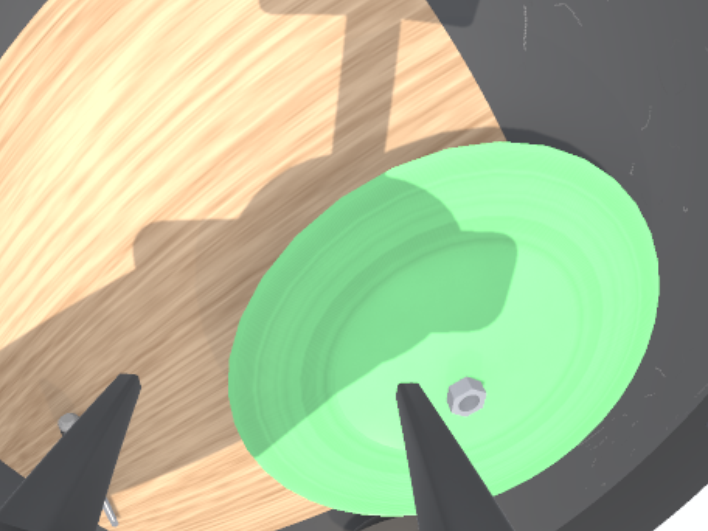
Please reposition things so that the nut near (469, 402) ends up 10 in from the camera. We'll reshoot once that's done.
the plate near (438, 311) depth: 7.6 in
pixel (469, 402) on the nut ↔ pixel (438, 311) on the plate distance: 2.6 in
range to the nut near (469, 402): 8.7 in
